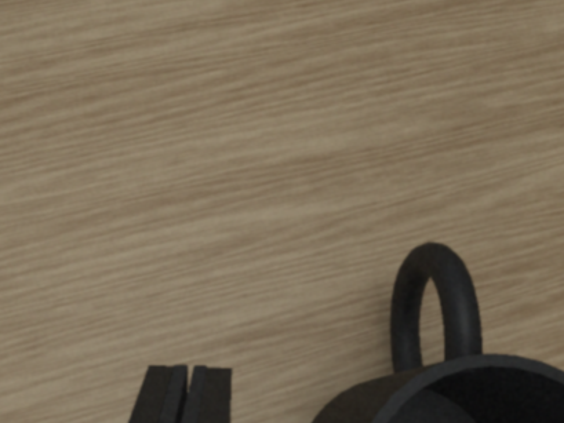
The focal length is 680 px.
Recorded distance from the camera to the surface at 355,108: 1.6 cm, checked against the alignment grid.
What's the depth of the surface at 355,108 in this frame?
About 27.6 cm, going by the photo. Is 1.6 cm a typo?

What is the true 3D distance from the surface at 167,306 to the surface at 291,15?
That's roughly 13.2 cm.

